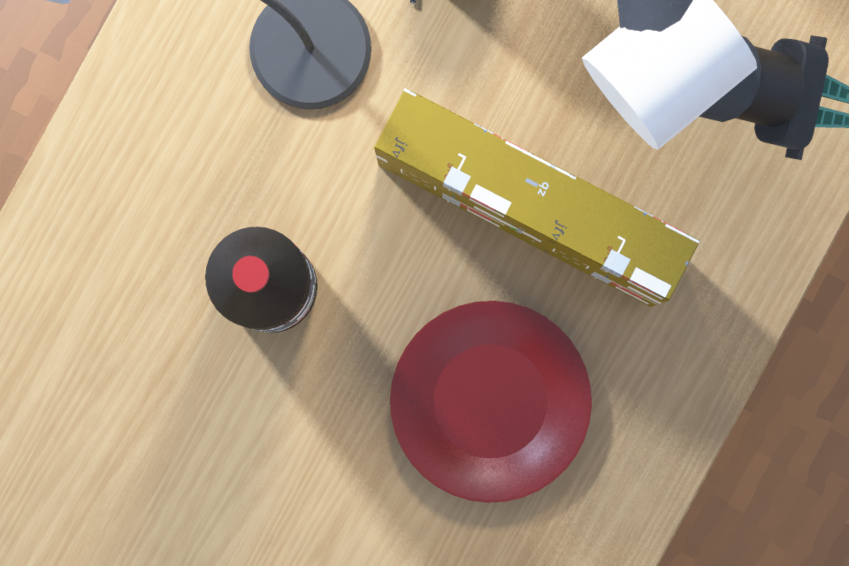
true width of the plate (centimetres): 19
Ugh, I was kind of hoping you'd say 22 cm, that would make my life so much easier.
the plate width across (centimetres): 19
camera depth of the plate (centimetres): 267
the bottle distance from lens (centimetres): 236
